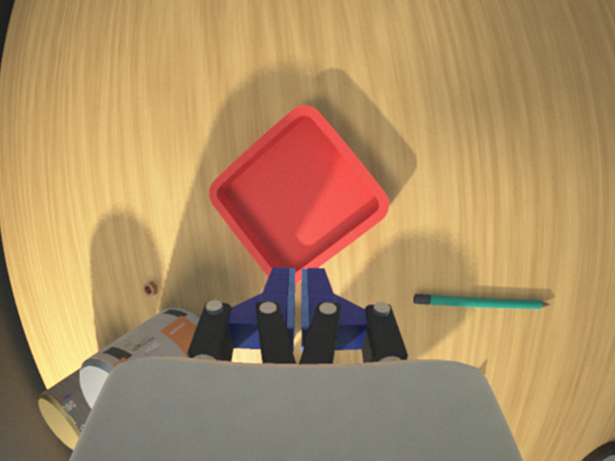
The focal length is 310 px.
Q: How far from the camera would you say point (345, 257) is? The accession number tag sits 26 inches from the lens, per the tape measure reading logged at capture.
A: 9 inches
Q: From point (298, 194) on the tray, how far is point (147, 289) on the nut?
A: 6.8 inches
